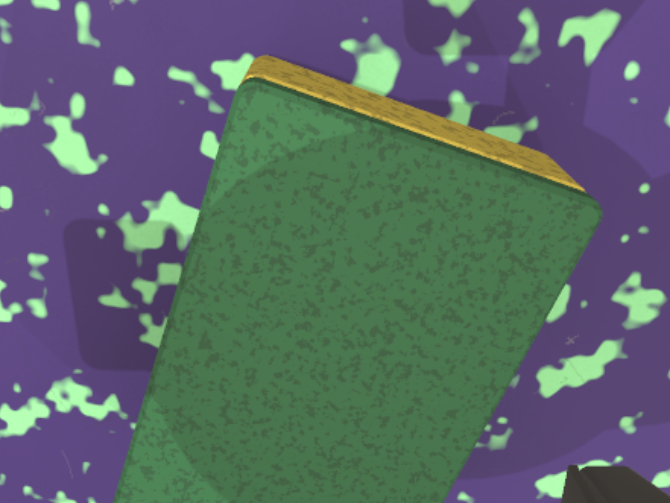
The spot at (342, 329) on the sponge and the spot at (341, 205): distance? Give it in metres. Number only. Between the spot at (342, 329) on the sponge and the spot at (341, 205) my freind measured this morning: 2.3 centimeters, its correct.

0.023

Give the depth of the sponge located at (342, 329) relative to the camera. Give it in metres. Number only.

0.125

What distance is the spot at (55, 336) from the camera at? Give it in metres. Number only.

0.16

